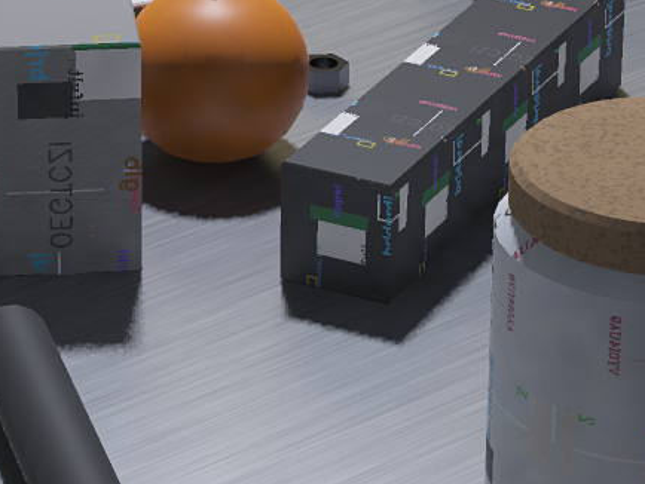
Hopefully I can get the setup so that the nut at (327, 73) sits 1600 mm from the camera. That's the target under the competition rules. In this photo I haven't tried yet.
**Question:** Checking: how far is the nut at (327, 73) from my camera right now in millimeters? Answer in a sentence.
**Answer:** I'd say 1487 mm.

